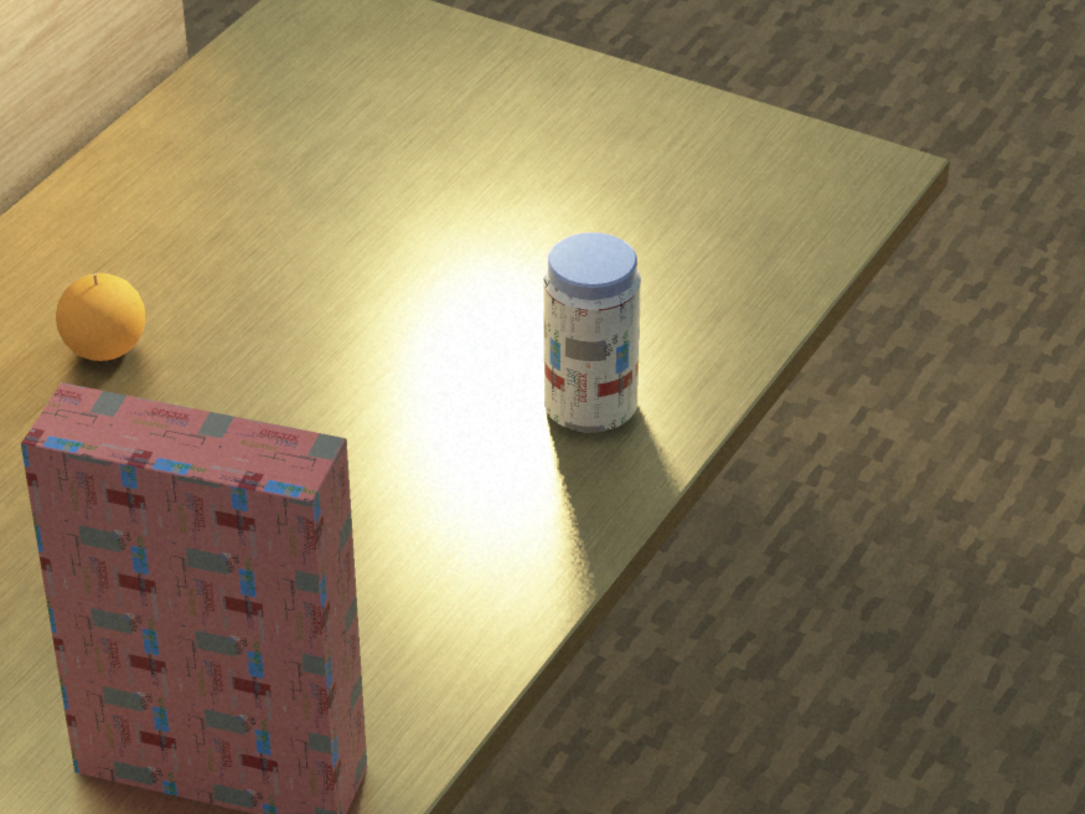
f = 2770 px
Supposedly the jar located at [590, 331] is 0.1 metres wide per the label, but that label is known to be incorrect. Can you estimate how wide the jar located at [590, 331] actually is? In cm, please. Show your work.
Distance ≈ 207.6 cm
Endpoints: (543, 332), (639, 332)
Span in the image = 639 - 543 = 96 px
True span = distance × span in the image / focal length = 207.6 × 96 / 2770 = 7.2 cm
